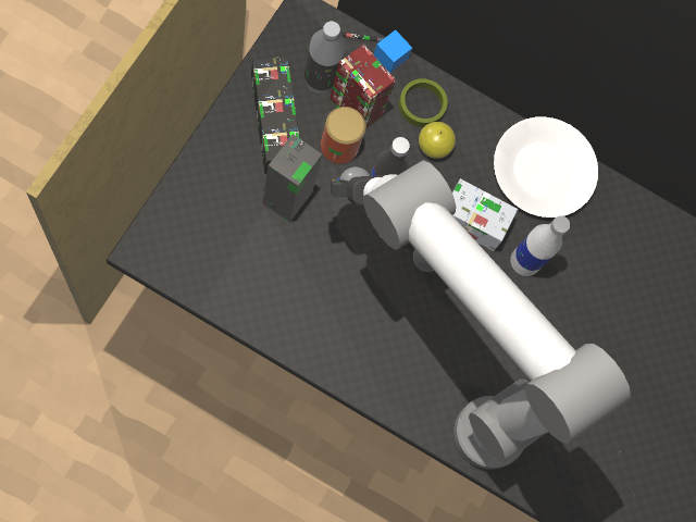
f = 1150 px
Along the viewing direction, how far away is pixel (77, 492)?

2.72 m

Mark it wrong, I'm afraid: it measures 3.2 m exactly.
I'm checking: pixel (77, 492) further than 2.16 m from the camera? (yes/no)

Yes

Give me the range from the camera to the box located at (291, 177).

2.33 m

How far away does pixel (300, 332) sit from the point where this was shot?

2.49 m

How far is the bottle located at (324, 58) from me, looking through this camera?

2.48 m

